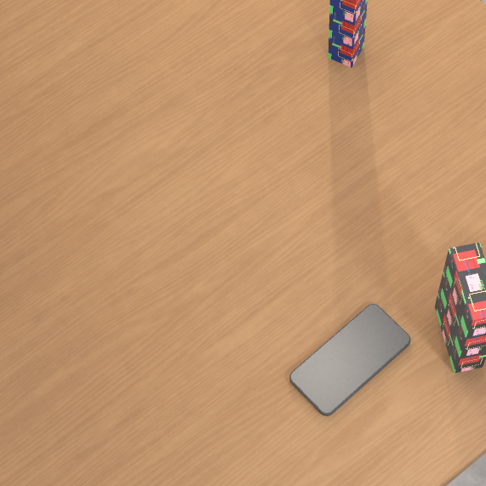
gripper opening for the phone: 0.07m
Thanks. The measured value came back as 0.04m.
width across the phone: 0.04m
